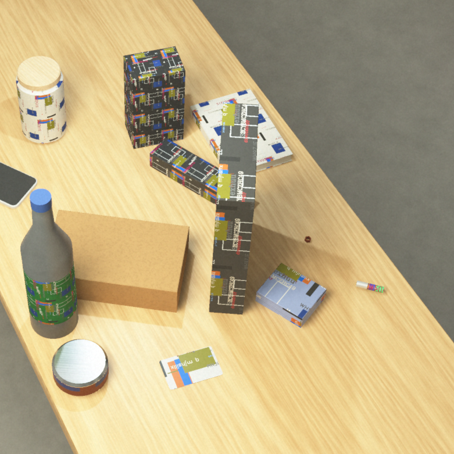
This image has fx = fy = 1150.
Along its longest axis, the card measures 9 centimeters.
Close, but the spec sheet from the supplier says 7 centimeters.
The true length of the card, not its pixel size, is 7 centimeters.
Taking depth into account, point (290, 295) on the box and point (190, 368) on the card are 17 centimeters apart.
